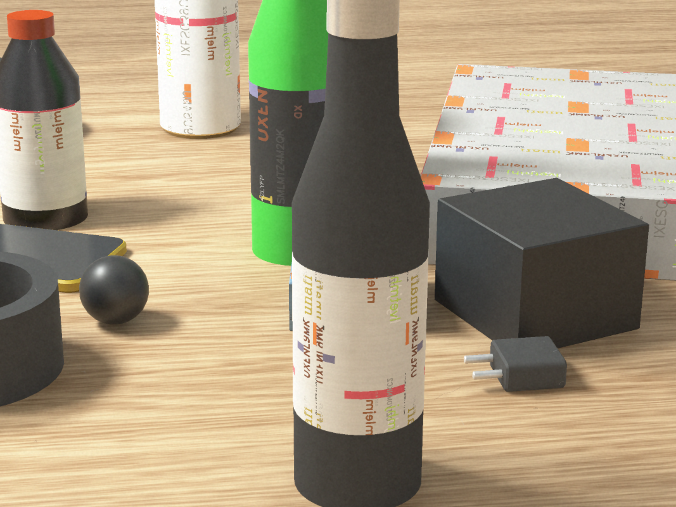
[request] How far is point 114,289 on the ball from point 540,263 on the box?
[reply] 23.8 centimeters.
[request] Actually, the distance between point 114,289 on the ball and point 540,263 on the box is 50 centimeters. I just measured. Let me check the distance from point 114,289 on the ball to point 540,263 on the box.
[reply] 50 centimeters.
